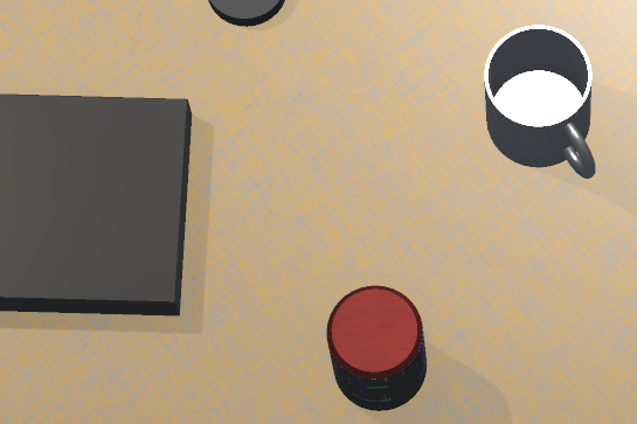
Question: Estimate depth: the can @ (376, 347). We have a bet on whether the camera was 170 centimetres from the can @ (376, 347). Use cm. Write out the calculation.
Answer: Real size ≈ 7.2 cm
Opposite edges: (330, 354), (423, 342)
Size in pixels = √((423 − 330)² + (354 − 342)²) = 94 px
Focal length ≈ 3880 px
Depth = focal length × real size ÷ size in pixels = 3880 × 7.2 ÷ 94 = 297.2 cm
